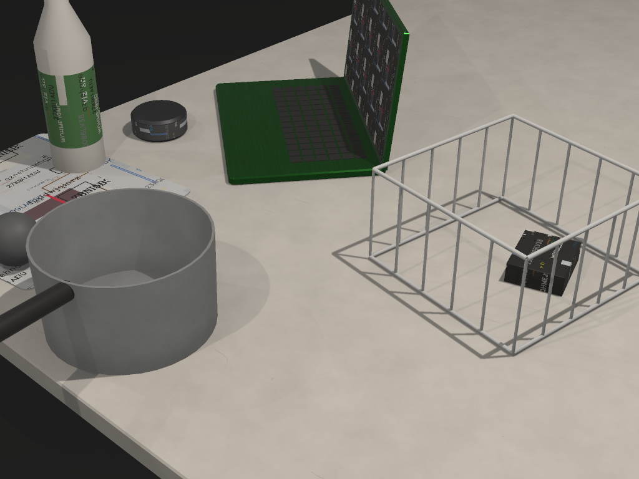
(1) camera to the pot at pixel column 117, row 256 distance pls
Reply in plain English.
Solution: Looks like 1171 mm.
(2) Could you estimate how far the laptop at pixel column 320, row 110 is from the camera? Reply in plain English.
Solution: It's about 1547 mm away.
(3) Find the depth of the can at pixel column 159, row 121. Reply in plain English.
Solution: 1462 mm or so.
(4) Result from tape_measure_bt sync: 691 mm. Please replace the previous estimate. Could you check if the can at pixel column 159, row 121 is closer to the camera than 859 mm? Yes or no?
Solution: yes
